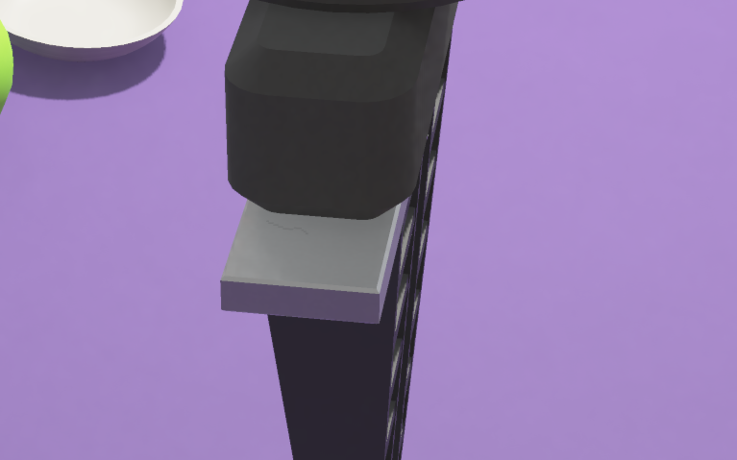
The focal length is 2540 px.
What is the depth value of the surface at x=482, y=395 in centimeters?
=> 101.5 cm
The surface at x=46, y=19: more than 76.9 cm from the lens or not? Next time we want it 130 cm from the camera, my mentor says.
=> Yes
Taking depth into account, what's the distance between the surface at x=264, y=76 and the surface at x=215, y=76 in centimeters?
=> 82.9 cm
